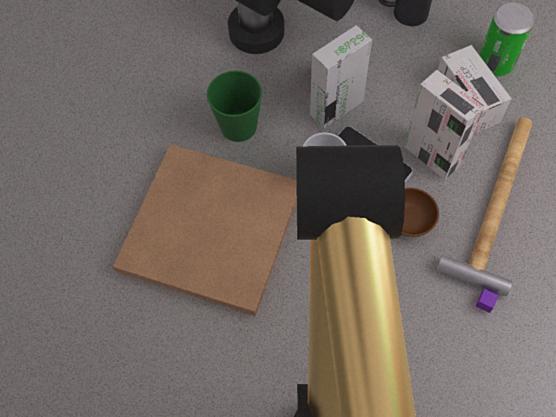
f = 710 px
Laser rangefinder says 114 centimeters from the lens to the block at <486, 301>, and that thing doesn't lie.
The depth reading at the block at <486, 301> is 114 centimeters.
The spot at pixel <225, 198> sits 123 centimeters from the camera.
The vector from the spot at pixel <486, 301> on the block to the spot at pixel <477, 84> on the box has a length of 39 centimeters.
